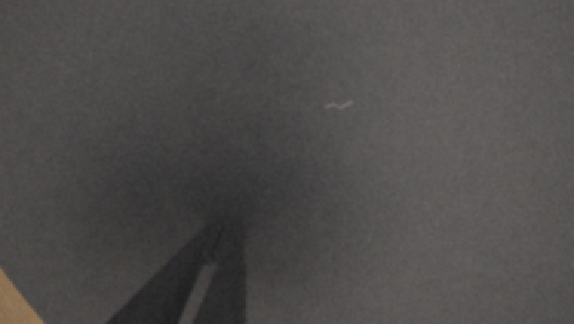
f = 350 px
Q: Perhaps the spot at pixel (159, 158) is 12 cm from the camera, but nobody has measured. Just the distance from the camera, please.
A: 9.8 cm
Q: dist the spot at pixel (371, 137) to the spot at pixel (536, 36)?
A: 6 cm
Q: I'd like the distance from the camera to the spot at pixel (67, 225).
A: 10.9 cm
